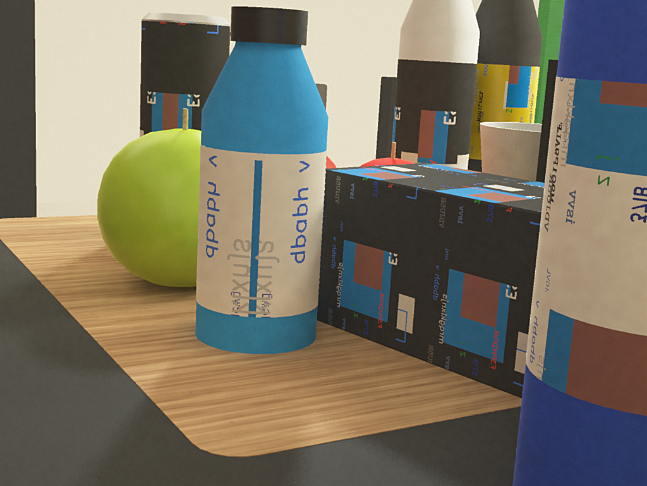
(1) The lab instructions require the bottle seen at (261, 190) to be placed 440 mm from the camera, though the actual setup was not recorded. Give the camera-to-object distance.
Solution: 344 mm
